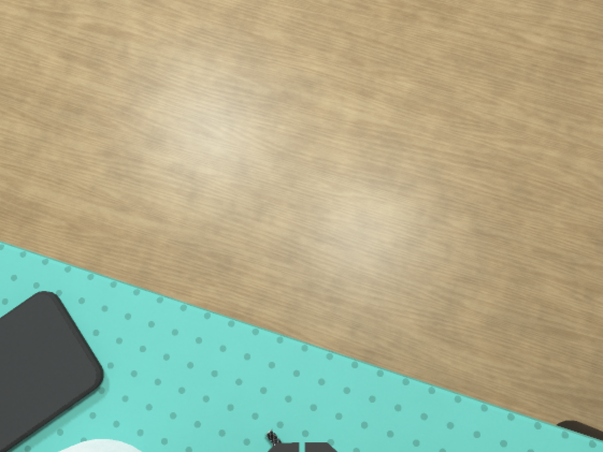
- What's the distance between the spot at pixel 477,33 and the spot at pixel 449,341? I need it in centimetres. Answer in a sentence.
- The straight-line distance between the spot at pixel 477,33 and the spot at pixel 449,341 is 64.2 cm.
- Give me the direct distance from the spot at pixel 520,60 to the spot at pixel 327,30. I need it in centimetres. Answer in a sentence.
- Measured point to point, the spot at pixel 520,60 and the spot at pixel 327,30 are 40.7 cm apart.
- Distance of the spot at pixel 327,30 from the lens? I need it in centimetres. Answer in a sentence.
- The spot at pixel 327,30 has a depth from the camera of 131.4 cm.
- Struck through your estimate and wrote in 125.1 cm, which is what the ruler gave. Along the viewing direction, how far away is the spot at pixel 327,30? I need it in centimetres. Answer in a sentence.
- The distance between the lens and the spot at pixel 327,30 is 125.1 cm.
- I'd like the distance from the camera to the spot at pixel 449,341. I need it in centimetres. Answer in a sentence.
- The spot at pixel 449,341 is at a depth of 113.2 cm.
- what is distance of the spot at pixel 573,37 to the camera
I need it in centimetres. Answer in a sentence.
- The distance between the lens and the spot at pixel 573,37 is 121.2 cm.
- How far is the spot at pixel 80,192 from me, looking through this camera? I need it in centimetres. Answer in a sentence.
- In camera coordinates, the spot at pixel 80,192 has a depth of 123.2 cm.
